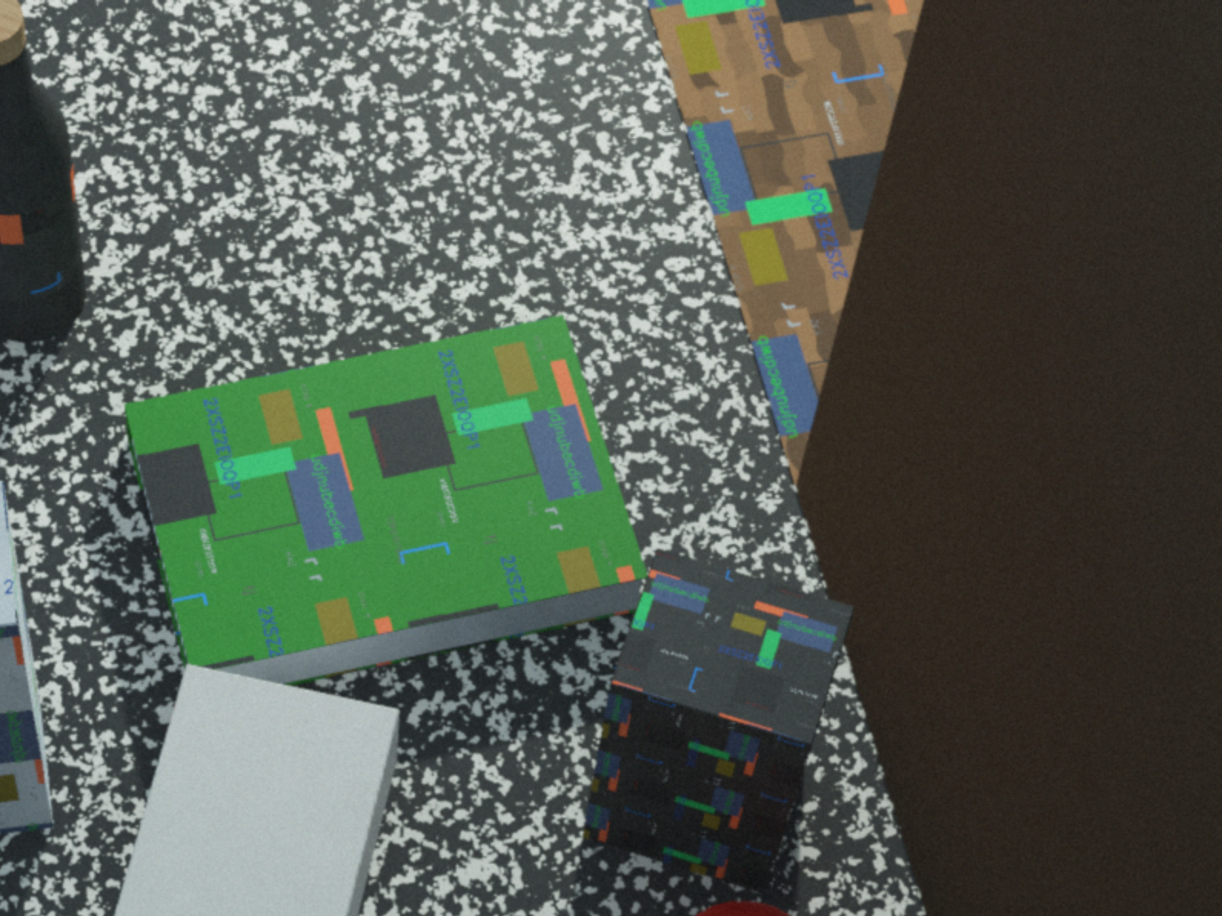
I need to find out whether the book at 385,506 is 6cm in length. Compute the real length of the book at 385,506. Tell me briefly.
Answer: The longest visible dimension of the book at 385,506 is 23cm.
